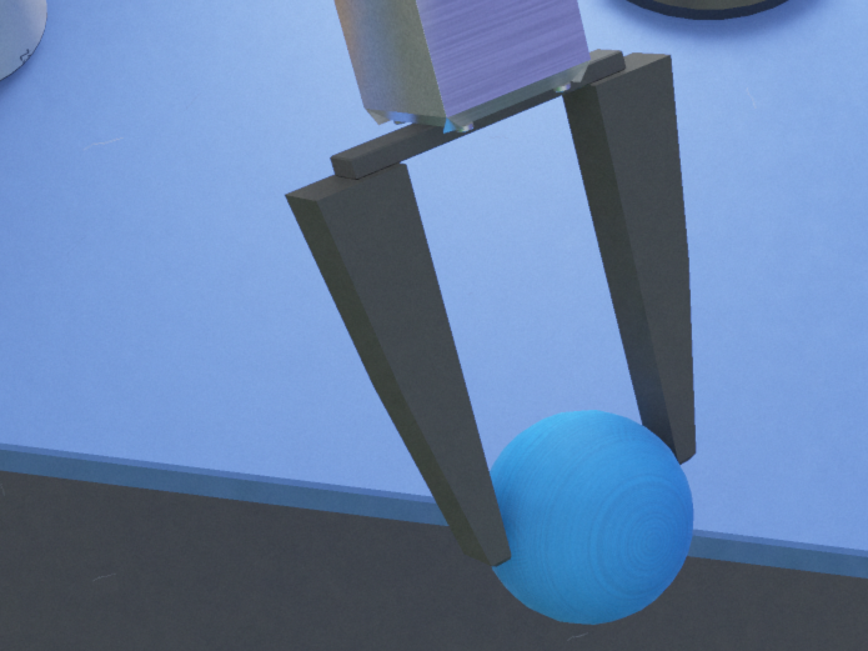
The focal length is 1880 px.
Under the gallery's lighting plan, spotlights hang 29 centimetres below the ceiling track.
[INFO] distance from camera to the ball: 55 centimetres.
